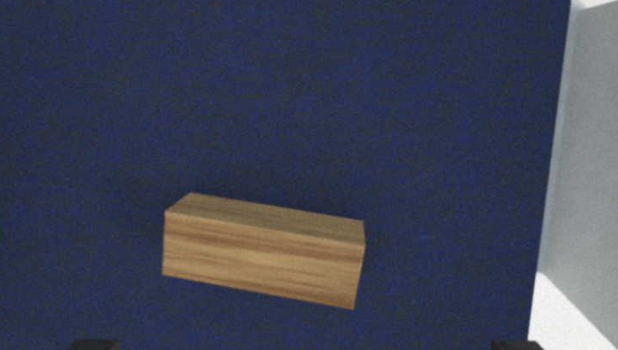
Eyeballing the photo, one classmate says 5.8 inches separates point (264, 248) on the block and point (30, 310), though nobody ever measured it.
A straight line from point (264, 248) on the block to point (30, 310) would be 7.8 inches long.
